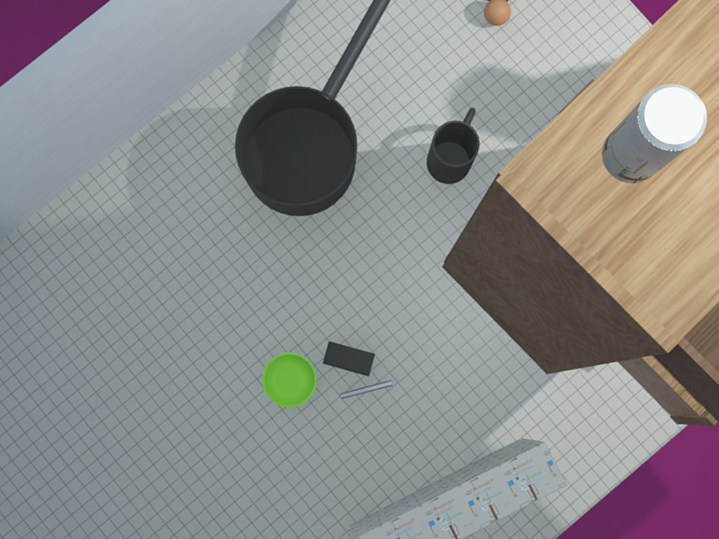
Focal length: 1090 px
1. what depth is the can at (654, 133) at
Estimated at 84.8cm.
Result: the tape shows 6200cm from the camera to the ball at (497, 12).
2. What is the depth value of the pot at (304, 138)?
The pot at (304, 138) sits about 159.5cm away.
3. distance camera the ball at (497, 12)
I think there's been a mix-up: it looks like 158.5cm, not 6200cm.
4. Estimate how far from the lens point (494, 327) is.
Point (494, 327) sits about 156.5cm away.
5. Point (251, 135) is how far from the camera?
It's 159.3cm away.
